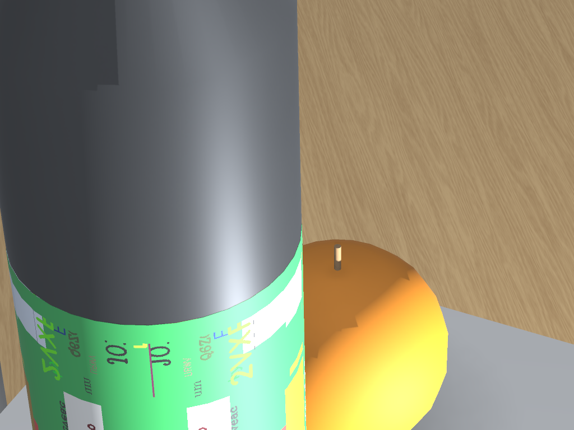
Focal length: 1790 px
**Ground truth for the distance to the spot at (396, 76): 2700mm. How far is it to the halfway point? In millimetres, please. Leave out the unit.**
1350

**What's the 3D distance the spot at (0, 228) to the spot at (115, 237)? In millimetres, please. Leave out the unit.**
2034

